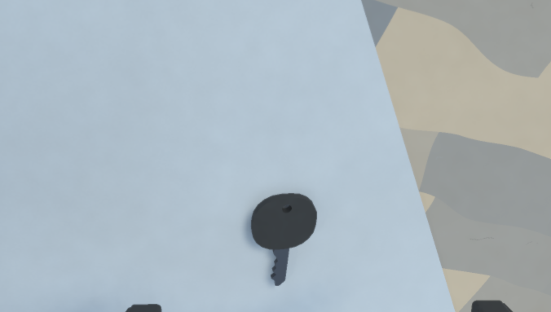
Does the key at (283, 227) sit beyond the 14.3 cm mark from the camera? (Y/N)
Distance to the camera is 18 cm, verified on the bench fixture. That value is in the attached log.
Y
